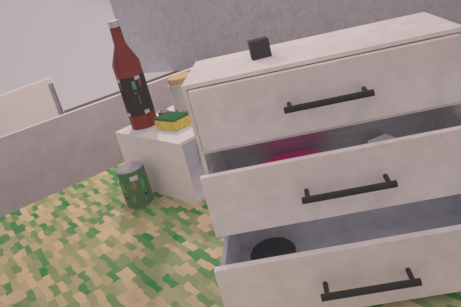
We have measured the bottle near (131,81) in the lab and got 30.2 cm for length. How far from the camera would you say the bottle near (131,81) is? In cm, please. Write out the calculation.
Real span: about 30.2 cm, as given
Opposite edges: (112, 20), (146, 127)
Span in the image = sqrt((146 - 112)^2 + (127 - 20)^2) = 112 px
Focal length: about 470 px
Distance = focal length * real span / span in the image = 470 * 30.2 / 112 = 126.7 cm
